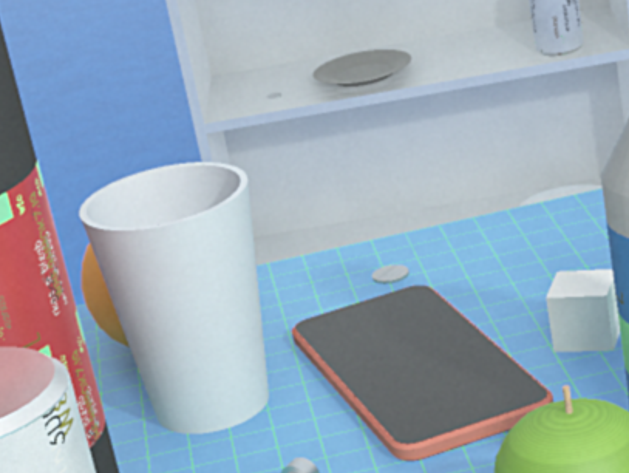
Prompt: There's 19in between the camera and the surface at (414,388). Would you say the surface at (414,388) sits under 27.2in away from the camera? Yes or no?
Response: Yes

